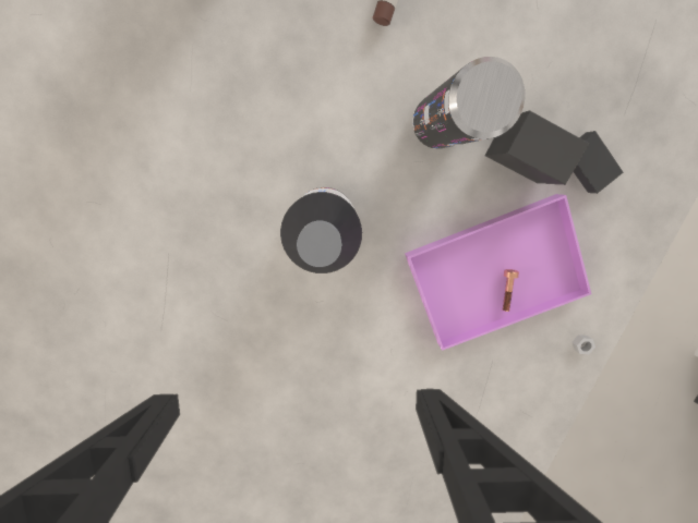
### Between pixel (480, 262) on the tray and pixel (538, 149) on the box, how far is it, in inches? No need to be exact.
5 in

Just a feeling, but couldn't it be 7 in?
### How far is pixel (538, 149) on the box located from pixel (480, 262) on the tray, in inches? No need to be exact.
5 in

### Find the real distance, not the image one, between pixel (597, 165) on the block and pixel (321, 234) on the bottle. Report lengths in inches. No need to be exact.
12 in

